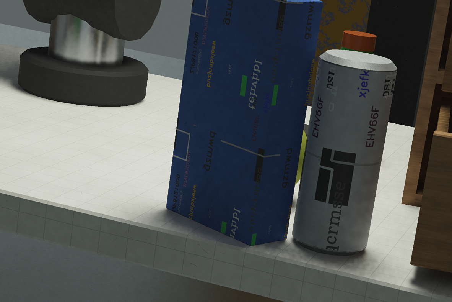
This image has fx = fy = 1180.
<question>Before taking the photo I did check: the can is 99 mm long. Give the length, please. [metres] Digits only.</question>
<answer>0.099</answer>
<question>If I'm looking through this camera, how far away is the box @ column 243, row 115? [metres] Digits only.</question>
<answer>0.568</answer>
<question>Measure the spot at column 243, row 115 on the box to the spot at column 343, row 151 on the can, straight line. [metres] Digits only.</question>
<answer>0.051</answer>
